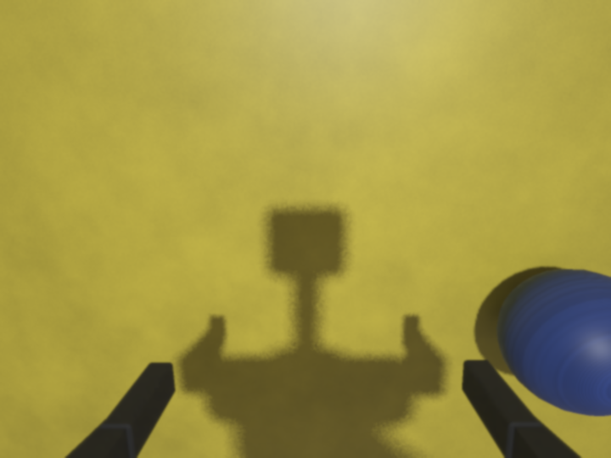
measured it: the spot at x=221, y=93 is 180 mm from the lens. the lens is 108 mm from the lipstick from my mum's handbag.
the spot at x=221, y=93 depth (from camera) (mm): 180
